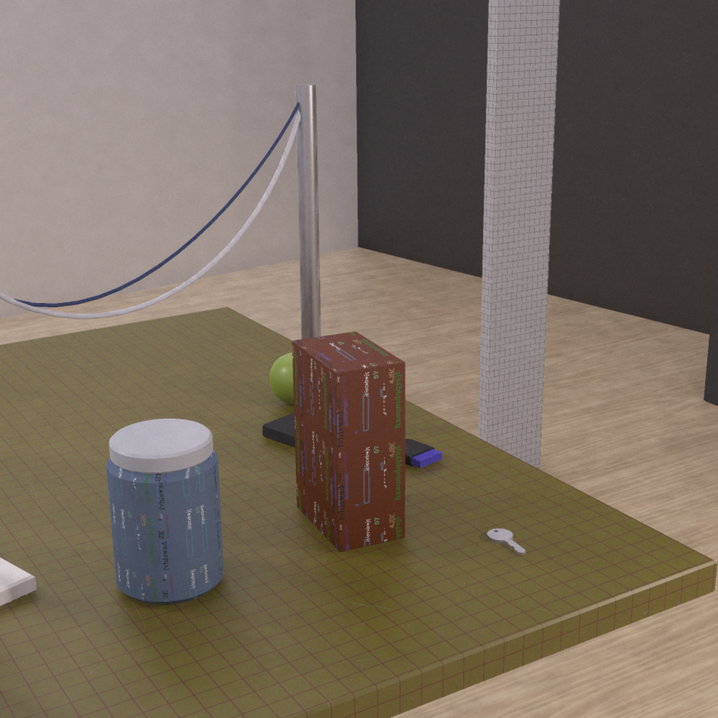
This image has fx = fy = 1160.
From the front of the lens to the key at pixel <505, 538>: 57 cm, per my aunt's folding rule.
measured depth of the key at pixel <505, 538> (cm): 57
